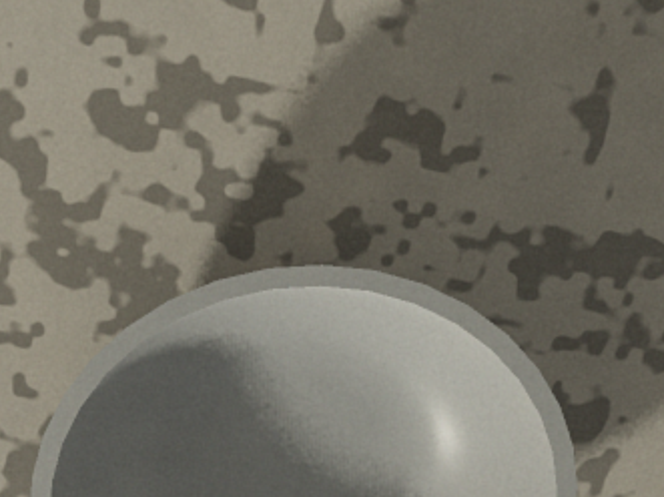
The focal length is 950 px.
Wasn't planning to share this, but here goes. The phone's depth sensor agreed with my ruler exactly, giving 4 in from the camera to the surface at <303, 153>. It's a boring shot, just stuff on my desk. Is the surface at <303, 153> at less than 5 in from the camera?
Yes

